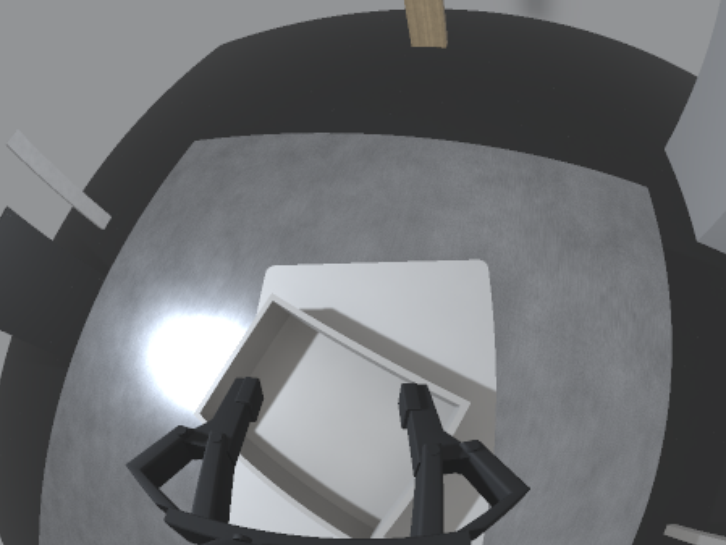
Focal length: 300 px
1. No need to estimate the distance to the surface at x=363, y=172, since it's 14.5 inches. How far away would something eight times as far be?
It works out to 116 inches.
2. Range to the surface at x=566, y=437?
7.6 inches.
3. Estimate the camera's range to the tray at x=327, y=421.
9.4 inches.
